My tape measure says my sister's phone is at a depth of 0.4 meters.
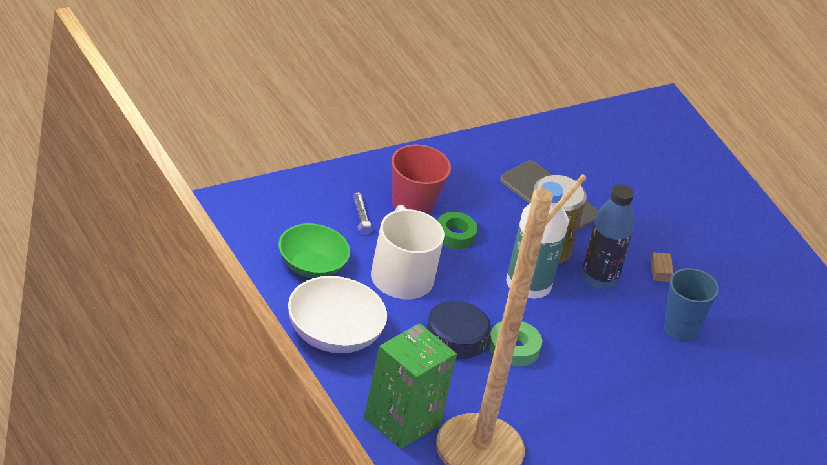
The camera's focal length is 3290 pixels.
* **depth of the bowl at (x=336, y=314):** 4.4 meters
